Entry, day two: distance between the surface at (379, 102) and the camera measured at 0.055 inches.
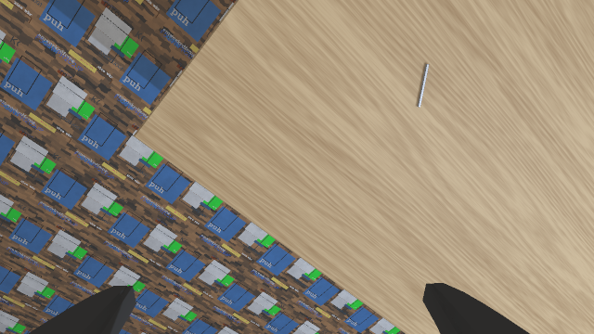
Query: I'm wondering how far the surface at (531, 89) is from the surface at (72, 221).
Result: 65.6 inches
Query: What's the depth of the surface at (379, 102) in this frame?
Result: I think there's been a mix-up: it looks like 13.3 inches, not 0.055 inches.
